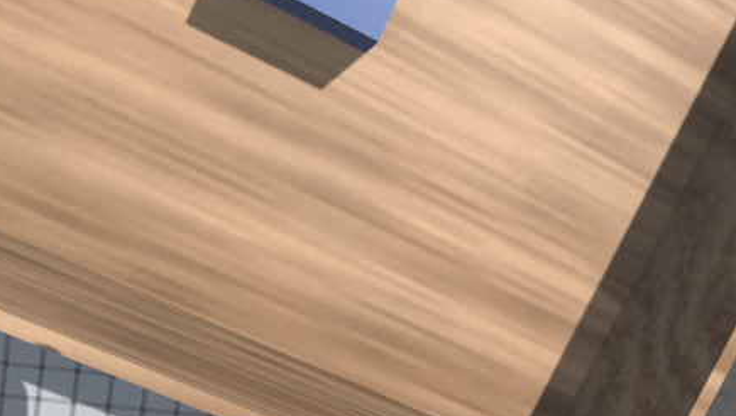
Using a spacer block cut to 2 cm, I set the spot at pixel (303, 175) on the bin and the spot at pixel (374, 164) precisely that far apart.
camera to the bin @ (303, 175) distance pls 21.3 cm.
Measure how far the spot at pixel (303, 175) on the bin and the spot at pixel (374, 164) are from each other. 2 cm.
